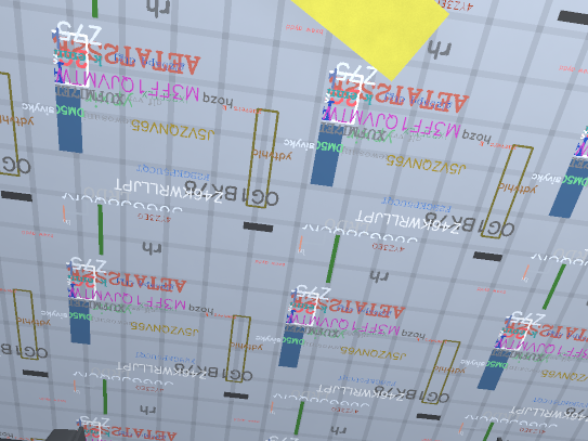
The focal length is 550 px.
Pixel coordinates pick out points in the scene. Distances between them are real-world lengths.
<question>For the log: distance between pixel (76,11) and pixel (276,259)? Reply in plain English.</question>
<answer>Around 25.7 cm.</answer>
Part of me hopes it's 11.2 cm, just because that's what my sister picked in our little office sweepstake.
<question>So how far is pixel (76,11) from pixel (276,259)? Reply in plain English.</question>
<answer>Roughly 25.7 cm.</answer>
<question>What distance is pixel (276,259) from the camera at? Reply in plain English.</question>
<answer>Roughly 50.3 cm.</answer>
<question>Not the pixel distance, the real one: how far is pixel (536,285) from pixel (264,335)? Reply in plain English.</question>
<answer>Close to 26 cm.</answer>
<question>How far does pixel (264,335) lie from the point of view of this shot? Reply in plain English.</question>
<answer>Somewhere near 54.7 cm.</answer>
